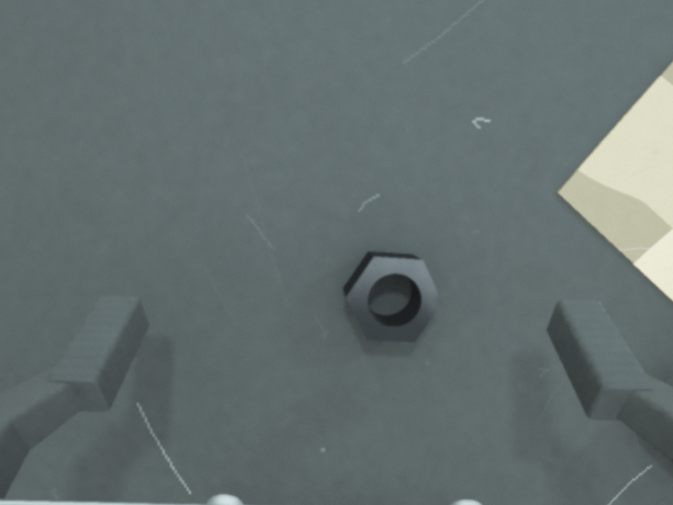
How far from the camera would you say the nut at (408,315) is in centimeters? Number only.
14.5
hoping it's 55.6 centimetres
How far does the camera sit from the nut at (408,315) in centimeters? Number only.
14.5
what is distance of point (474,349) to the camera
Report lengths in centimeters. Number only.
15.8
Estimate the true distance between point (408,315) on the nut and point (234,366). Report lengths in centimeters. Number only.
6
